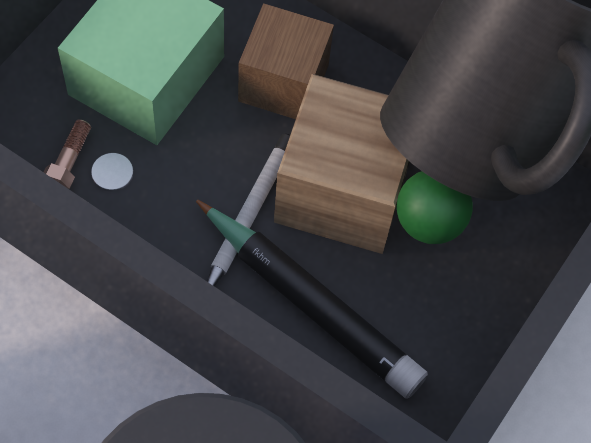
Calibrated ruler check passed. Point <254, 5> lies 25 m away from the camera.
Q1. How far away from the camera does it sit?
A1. That 25 m doesn't fit this picture. I'd estimate 25.1 in.

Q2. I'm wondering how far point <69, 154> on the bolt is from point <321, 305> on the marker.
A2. 5.4 in.

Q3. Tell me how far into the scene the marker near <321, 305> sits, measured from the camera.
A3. 21.9 in.

